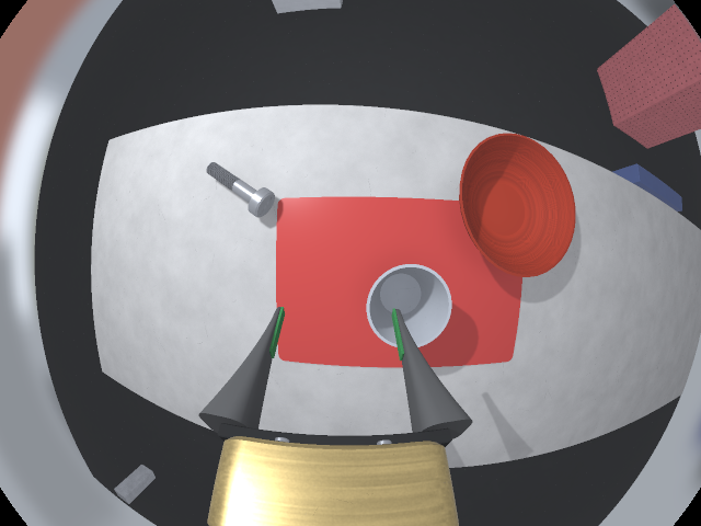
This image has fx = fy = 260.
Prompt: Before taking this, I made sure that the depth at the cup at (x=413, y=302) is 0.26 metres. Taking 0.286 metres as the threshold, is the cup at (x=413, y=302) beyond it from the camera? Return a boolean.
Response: False

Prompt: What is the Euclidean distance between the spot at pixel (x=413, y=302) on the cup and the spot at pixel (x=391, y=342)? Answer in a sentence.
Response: It comes to 0.074 metres.

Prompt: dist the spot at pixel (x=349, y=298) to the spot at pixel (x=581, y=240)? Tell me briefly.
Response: Straight line: 0.31 metres.

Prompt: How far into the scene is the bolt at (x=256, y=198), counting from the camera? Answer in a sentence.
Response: The depth is 0.242 metres.

